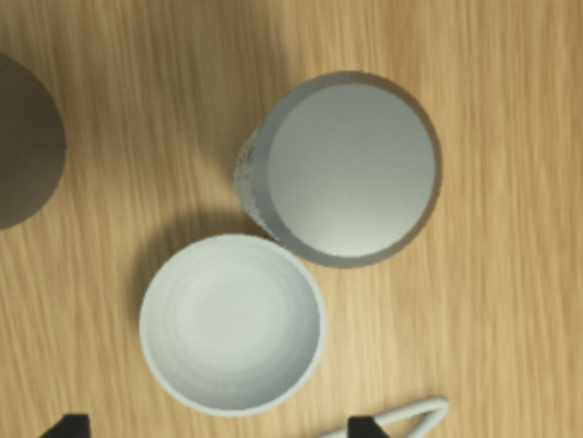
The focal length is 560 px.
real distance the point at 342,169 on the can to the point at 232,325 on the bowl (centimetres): 15
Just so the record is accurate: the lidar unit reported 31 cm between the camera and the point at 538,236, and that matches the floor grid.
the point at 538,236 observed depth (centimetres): 31
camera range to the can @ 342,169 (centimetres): 15
